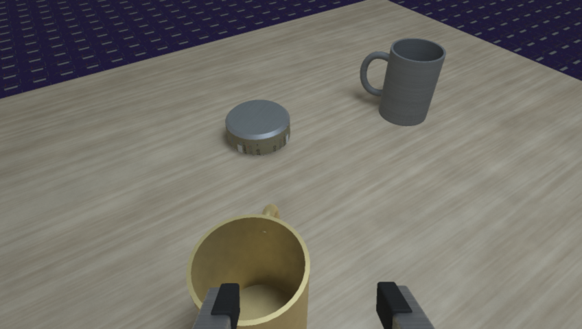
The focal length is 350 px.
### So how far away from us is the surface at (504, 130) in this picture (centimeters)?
48.6

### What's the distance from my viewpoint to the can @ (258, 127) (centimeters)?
44

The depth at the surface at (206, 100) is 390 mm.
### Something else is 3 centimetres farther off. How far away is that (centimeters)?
42

